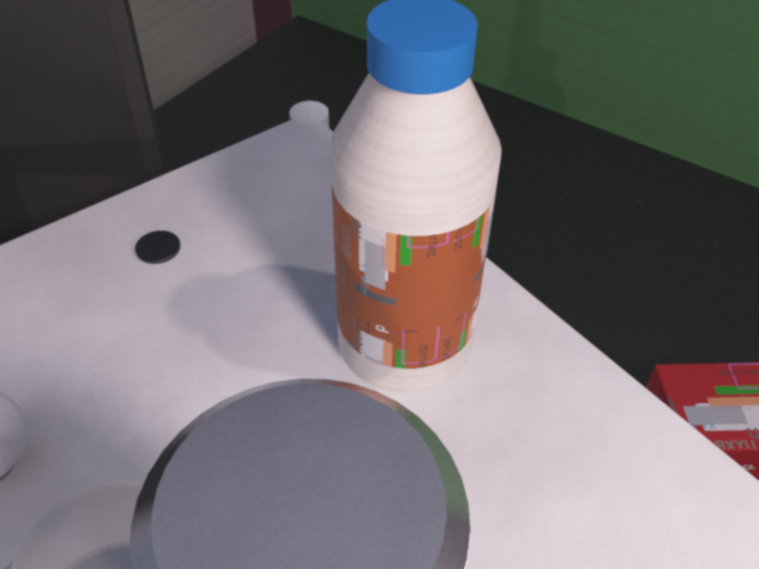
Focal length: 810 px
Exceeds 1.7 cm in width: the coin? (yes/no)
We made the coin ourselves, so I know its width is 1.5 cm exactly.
no
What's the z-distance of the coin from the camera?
26.8 cm
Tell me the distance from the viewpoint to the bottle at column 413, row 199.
17.8 cm
